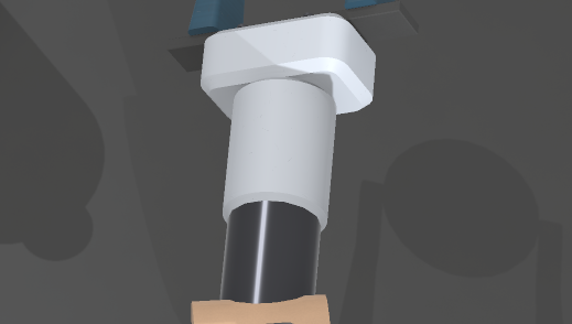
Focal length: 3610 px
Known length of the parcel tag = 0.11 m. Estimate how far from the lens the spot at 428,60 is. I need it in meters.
~1.92 m
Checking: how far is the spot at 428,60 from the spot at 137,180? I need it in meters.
~0.17 m
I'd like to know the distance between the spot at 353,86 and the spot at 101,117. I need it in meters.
~0.26 m
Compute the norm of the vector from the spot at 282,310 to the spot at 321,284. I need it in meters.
~0.25 m
